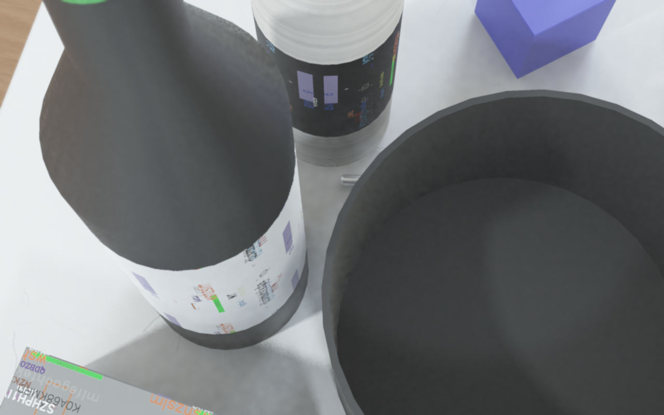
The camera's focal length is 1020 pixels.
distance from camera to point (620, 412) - 18.1 inches.
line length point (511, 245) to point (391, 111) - 3.5 inches.
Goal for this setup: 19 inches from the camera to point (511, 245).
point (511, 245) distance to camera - 19.1 inches.
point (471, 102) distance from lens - 16.1 inches.
